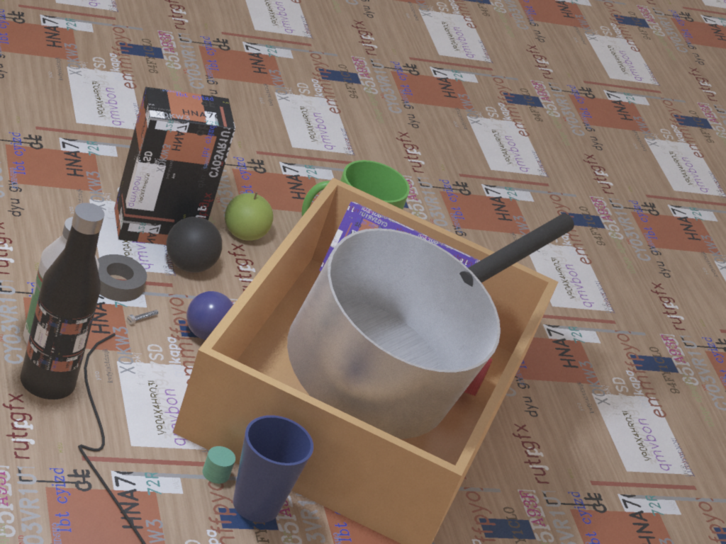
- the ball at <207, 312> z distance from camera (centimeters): 202
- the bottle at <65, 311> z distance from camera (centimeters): 183
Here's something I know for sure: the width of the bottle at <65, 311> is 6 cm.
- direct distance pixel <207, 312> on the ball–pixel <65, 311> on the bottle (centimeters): 23
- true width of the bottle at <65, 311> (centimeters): 6
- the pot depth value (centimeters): 205
